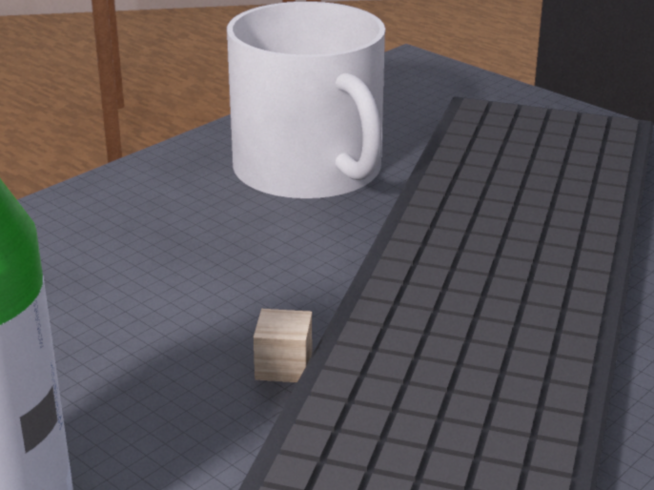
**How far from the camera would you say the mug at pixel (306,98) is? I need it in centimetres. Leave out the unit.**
64

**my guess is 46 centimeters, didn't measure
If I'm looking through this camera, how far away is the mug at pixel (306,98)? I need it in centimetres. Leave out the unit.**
64

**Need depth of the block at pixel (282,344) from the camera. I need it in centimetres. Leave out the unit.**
51.4

